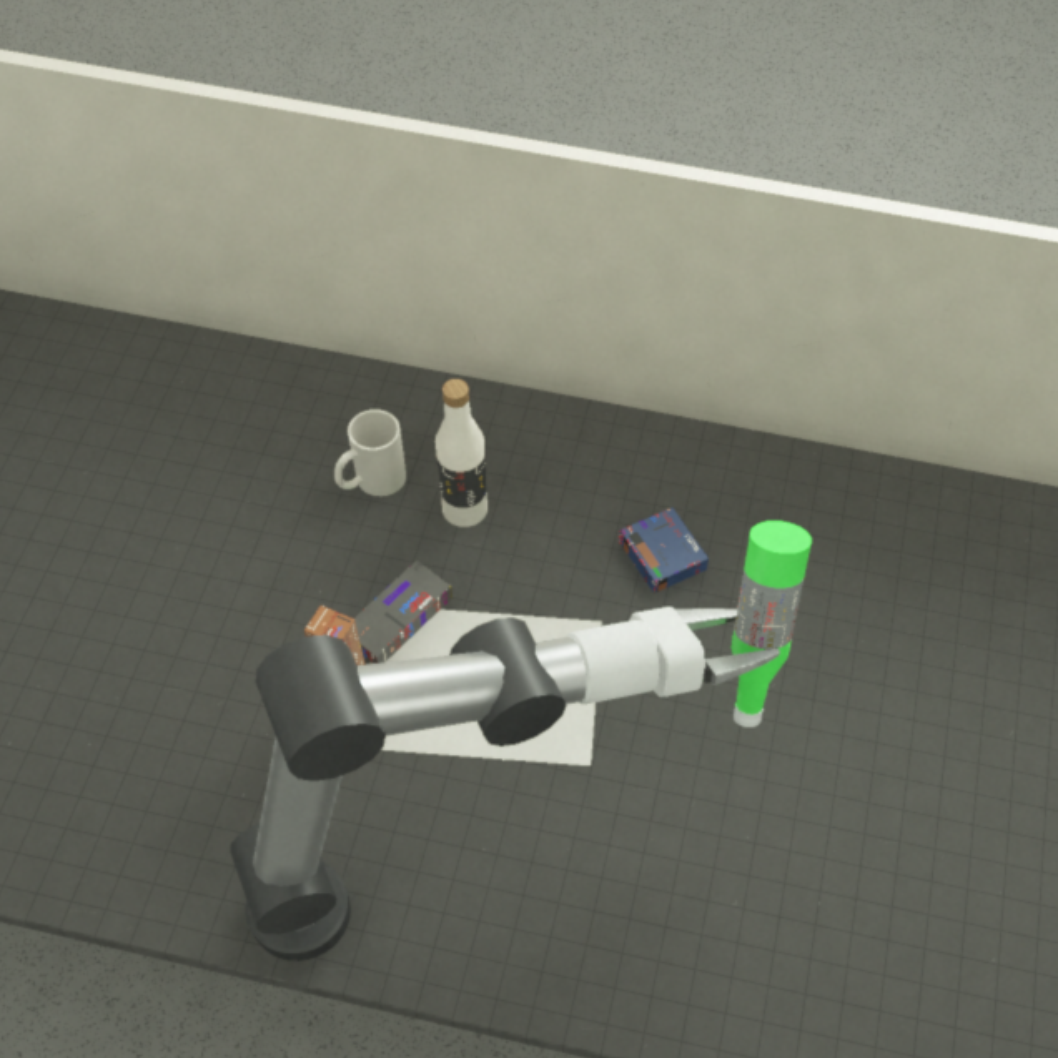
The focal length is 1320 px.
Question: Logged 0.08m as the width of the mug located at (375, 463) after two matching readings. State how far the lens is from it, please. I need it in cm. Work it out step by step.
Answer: Real span = 8.0 cm (given)
Opposite edges: (346, 452), (401, 452)
Span in pixels = 401 − 346 = 55 px
Distance = focal length × real span / span in pixels = 1320 × 8.0 / 55 = 192.0 cm
